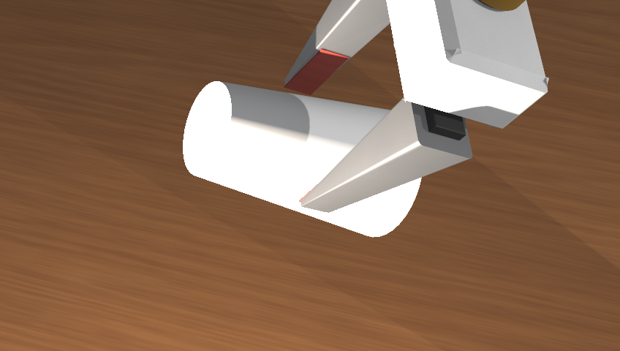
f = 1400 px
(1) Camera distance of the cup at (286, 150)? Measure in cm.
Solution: Roughly 71.7 cm
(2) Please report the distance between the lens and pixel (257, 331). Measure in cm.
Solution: Roughly 116.1 cm
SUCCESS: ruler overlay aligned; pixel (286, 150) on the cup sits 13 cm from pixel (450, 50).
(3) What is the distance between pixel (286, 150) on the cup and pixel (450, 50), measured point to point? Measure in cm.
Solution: 13 cm
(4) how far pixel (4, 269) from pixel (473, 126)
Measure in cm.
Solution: Roughly 44 cm
